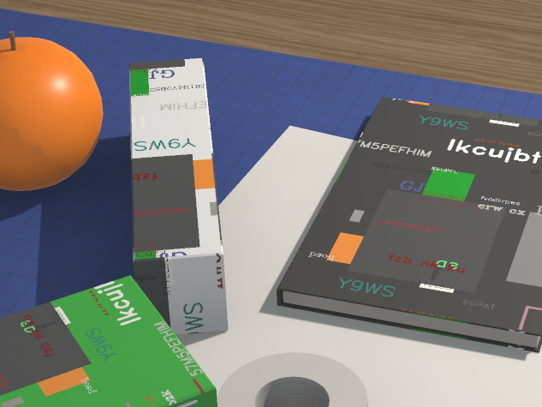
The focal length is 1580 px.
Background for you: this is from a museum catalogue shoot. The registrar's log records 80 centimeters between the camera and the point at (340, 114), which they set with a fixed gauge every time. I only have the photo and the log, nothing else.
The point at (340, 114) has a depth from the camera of 80 centimeters.
